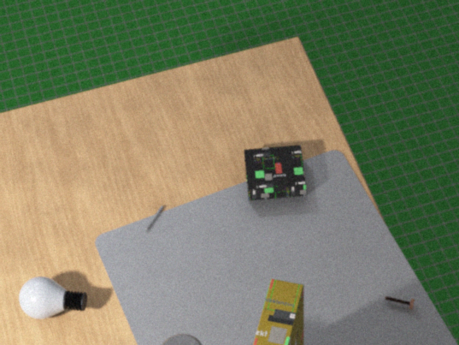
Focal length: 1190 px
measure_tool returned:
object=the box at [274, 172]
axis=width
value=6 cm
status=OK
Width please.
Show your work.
Physical size ≈ 6.0 cm (your figure)
No estimate is needed, so the answer is 6.0 cm.
